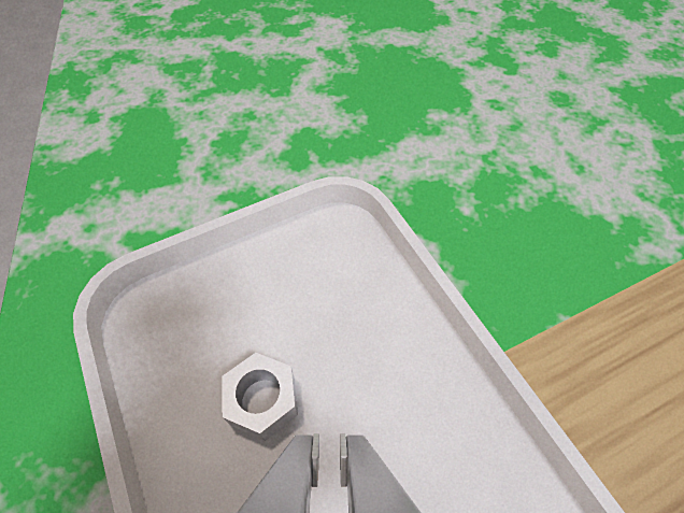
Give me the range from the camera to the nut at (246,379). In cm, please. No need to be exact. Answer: Roughly 22 centimetres
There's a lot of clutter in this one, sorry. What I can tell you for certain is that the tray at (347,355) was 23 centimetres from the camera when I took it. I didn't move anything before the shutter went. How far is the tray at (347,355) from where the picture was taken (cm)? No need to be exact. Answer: 23 centimetres
